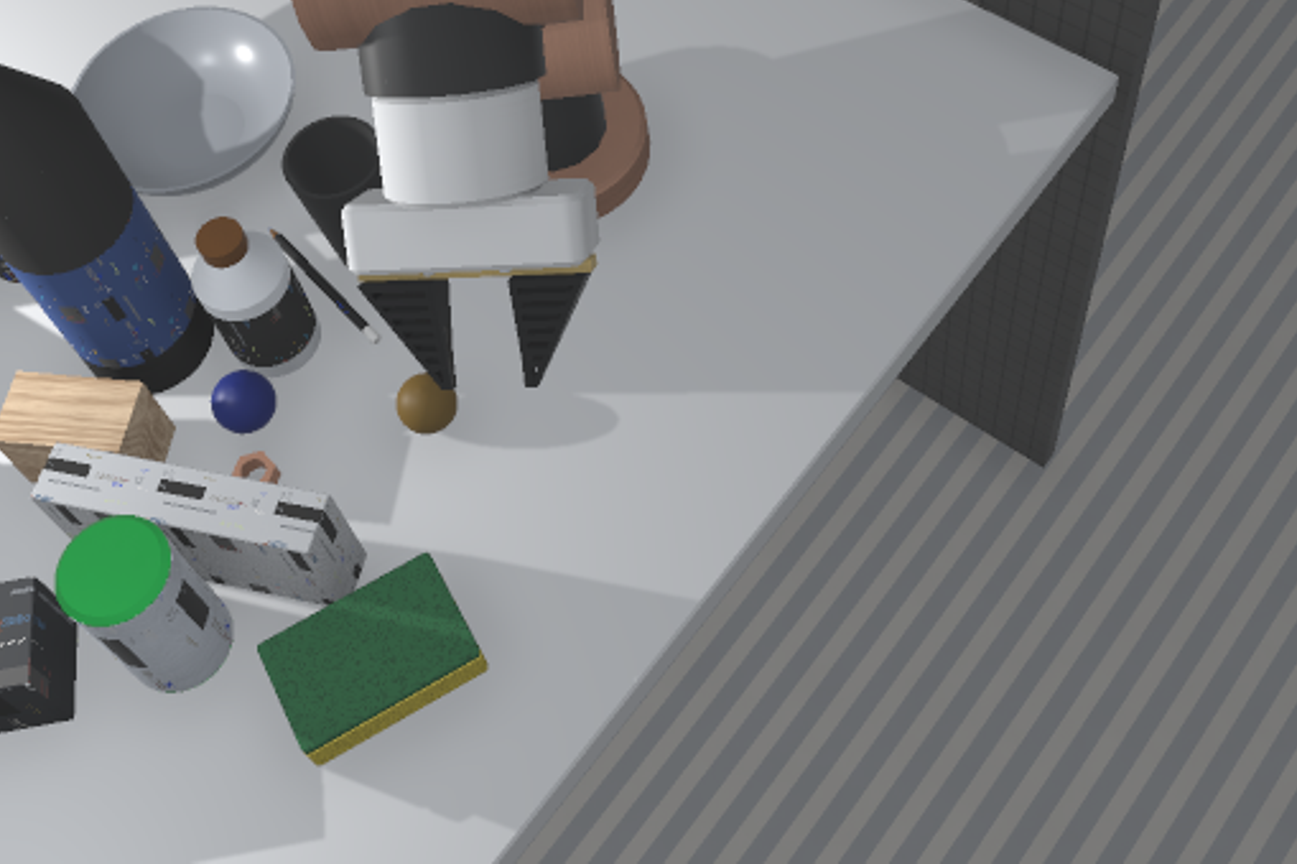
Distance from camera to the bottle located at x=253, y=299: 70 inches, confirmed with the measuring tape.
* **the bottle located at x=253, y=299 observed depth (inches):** 70
